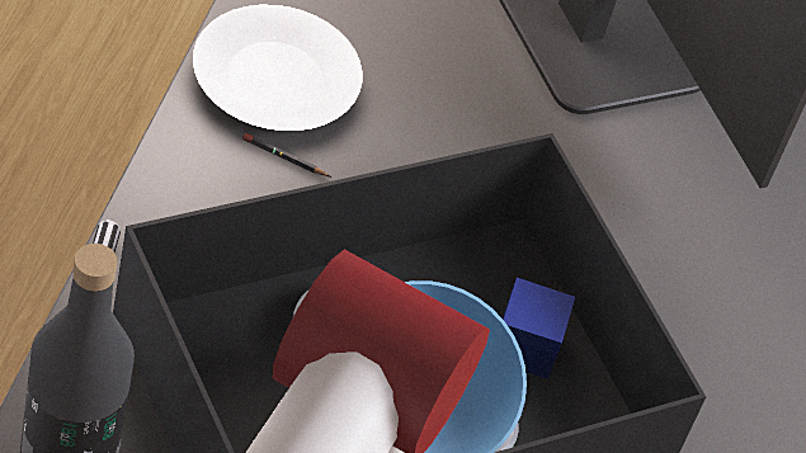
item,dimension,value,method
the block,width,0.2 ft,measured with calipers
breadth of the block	0.2 ft
